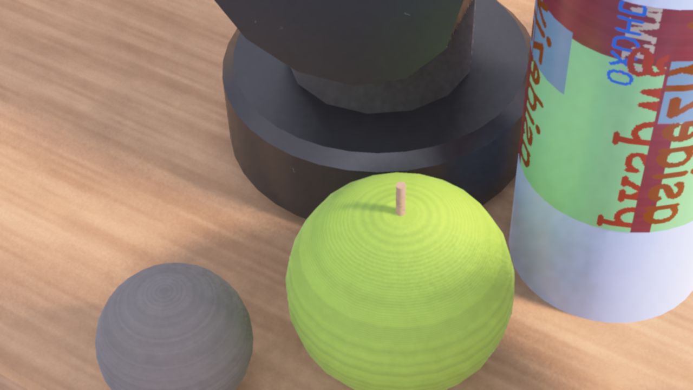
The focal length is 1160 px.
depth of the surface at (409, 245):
0.29 m.
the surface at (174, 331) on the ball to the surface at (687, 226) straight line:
0.14 m.
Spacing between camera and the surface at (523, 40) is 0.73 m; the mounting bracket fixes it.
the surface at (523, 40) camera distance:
0.73 m.
